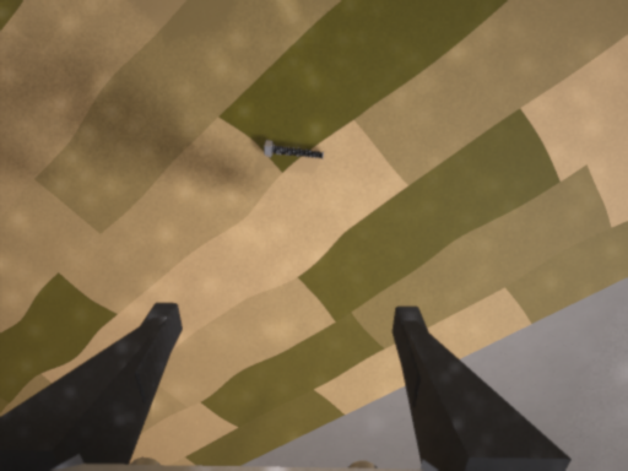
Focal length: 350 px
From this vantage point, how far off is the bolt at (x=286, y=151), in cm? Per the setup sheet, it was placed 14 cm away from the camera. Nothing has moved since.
14 cm from the camera.
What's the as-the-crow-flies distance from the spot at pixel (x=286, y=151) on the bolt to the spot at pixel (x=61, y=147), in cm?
9.5 cm
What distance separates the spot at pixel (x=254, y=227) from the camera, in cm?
The depth is 16.1 cm.
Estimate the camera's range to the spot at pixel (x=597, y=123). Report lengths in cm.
The camera is 13.5 cm from the spot at pixel (x=597, y=123).
